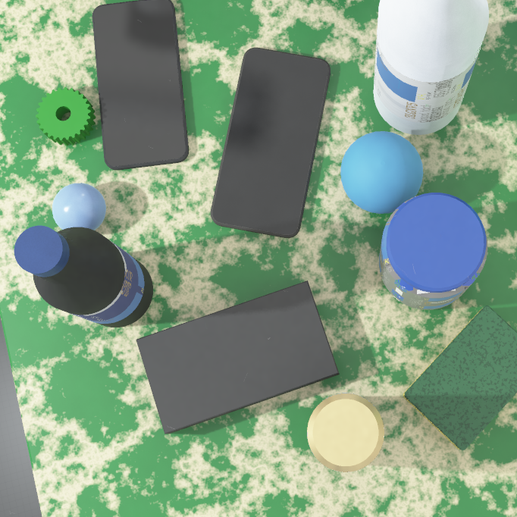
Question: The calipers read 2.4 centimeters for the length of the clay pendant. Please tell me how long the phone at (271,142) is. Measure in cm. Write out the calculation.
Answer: Depth ~ 92.3 cm
Edge pixels: (253, 231), (288, 53)
Size in the image = sqrt((288 - 253)**2 + (231 - 53)**2) = 181 px
Focal length ~ 1100 px
True size = depth * size in the image / focal length = 92.3 * 181 / 1100 = 15.2 cm
